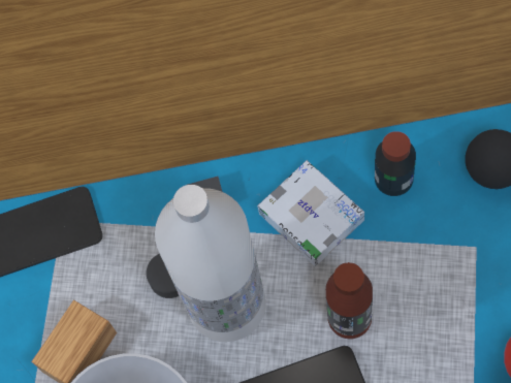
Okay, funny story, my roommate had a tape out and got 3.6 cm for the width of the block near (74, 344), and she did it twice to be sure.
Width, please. 3.6 cm
